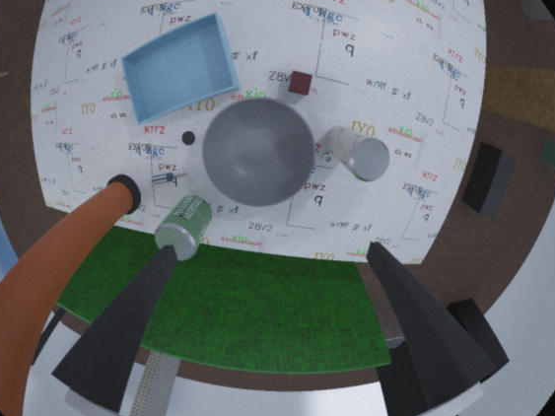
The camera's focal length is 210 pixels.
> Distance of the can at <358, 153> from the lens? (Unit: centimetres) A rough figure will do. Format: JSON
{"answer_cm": 22}
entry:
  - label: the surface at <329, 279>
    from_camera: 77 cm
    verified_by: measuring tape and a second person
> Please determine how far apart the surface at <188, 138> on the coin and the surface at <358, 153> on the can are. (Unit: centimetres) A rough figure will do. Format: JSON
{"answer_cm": 26}
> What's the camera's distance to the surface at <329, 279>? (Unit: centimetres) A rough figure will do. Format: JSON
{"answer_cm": 77}
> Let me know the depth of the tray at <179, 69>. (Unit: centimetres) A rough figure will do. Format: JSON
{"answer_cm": 26}
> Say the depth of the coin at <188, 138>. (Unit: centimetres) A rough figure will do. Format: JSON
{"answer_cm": 32}
